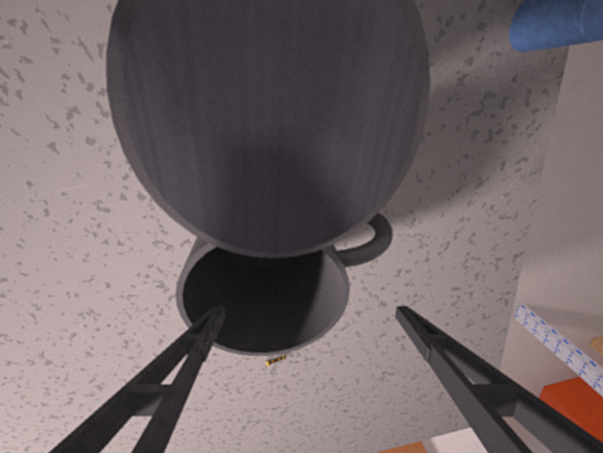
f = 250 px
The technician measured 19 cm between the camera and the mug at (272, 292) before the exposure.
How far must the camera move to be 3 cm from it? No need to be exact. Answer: 16 cm
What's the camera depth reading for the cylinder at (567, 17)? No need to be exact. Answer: 14 cm
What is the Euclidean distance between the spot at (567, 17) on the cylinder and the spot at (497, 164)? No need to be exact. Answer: 9 cm
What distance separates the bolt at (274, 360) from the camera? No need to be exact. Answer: 28 cm
